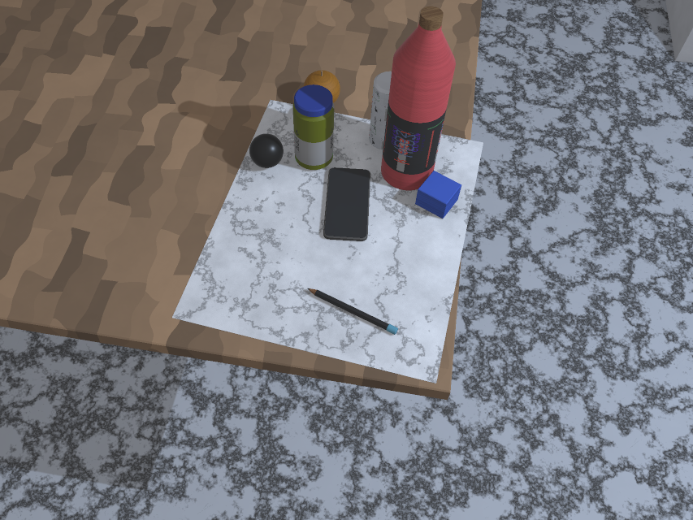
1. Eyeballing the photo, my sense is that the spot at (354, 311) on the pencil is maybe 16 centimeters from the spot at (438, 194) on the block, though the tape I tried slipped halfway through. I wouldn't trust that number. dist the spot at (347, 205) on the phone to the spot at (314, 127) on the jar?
13.5 centimeters
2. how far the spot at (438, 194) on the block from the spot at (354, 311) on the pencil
23.9 centimeters
